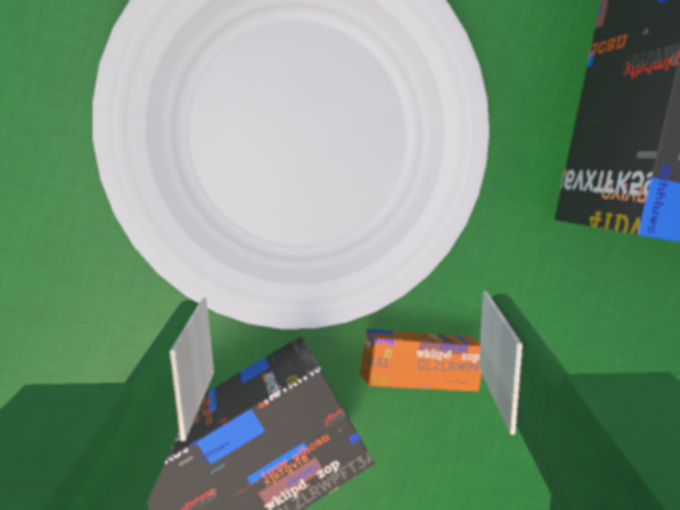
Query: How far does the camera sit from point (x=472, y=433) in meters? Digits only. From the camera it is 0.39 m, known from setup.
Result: 0.39
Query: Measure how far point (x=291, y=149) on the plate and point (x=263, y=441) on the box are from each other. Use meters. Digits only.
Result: 0.16
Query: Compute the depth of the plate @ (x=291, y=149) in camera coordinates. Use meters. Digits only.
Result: 0.33
